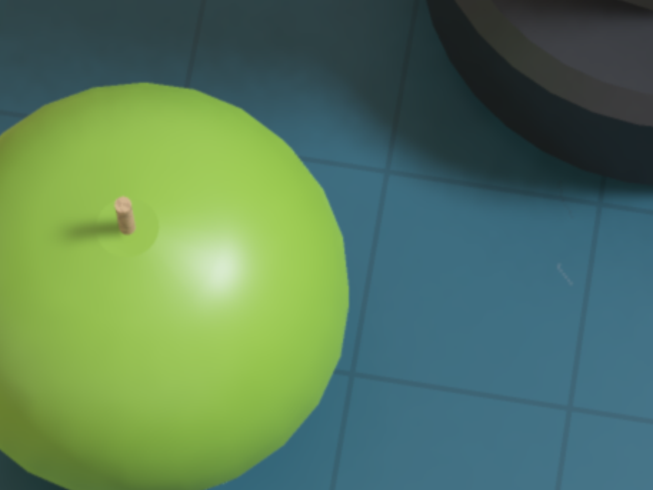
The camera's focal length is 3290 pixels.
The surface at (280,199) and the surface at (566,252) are 0.073 m apart.
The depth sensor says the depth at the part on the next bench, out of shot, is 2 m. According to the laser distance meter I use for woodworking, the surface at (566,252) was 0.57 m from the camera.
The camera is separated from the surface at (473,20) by 0.55 m.
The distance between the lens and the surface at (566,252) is 0.57 m.
